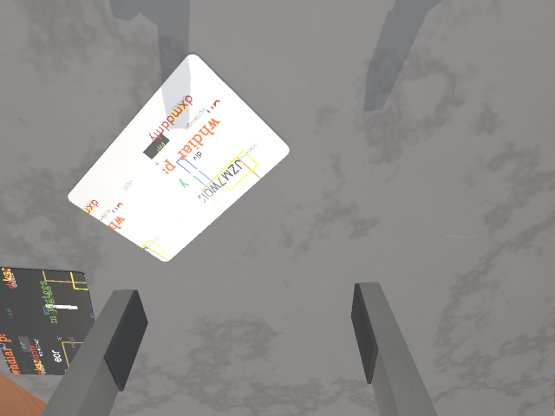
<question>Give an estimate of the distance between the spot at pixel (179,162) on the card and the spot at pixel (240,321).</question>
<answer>103 millimetres.</answer>
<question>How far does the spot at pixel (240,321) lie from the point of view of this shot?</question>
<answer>203 millimetres.</answer>
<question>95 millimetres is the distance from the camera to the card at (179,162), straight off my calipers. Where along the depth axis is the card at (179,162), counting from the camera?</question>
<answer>95 millimetres.</answer>
